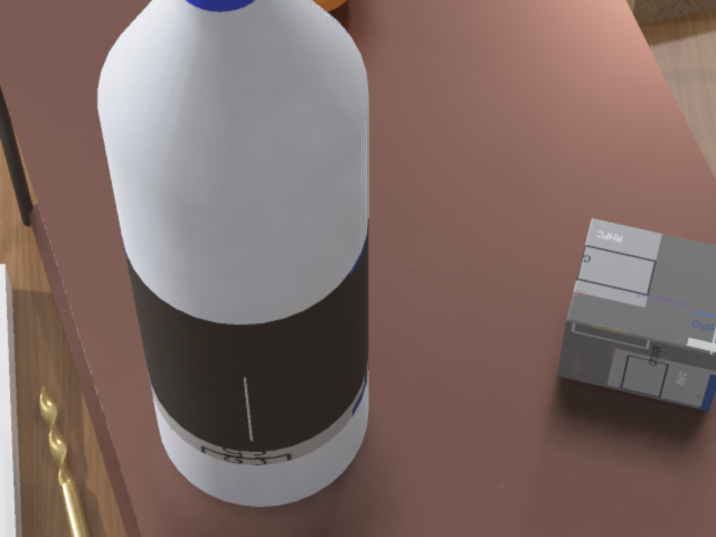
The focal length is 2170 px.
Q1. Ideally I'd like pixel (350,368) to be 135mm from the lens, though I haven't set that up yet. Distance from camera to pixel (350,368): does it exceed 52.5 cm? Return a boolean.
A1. True

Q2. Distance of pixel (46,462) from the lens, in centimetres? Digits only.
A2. 116.6

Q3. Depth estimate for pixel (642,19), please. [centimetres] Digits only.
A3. 130.5

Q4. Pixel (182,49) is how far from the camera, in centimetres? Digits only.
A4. 66

